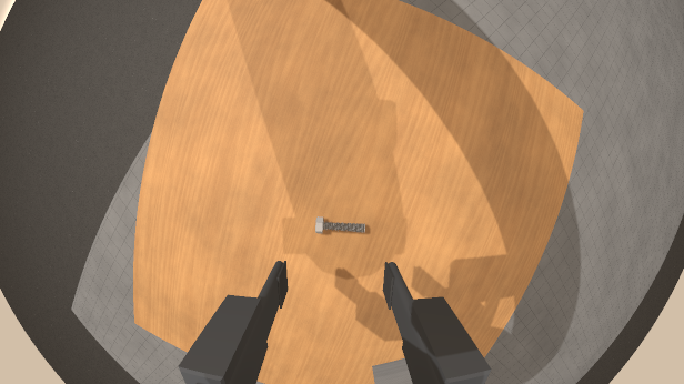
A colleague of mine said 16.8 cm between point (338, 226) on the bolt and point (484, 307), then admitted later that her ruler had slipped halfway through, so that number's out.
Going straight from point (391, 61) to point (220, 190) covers 18.6 cm.
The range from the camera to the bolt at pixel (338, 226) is 21.9 cm.
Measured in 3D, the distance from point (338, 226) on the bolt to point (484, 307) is 18.7 cm.
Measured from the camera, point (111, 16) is 99.3 cm away.
